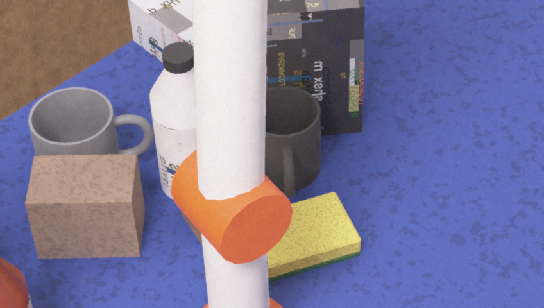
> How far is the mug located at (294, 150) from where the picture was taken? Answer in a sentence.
The distance between the lens and the mug located at (294, 150) is 129cm.
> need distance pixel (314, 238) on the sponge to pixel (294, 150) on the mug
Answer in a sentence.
In the real scene, pixel (314, 238) on the sponge and pixel (294, 150) on the mug are separated by 9.3cm, point to point.
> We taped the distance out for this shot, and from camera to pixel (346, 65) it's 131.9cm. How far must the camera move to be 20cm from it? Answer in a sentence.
That would be 111.9cm.
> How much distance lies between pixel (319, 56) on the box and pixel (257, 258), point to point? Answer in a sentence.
Taking depth into account, pixel (319, 56) on the box and pixel (257, 258) are 30.2cm apart.
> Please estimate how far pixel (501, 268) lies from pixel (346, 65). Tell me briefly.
Straight-line distance, pixel (501, 268) to pixel (346, 65): 25.2cm.
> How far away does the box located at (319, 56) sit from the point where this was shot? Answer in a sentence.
The scene depth at the box located at (319, 56) is 130.7cm.
